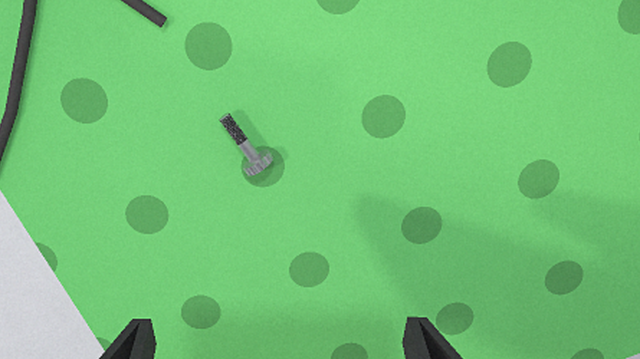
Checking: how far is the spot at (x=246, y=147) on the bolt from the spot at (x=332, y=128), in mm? roughly 28 millimetres
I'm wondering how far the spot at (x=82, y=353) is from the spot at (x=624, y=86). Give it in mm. roughly 200 millimetres
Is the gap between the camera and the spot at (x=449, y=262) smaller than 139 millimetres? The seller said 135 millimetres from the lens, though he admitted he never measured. no
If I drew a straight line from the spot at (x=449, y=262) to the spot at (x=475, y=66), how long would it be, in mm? roughly 66 millimetres
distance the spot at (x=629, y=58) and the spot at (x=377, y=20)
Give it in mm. roughly 79 millimetres
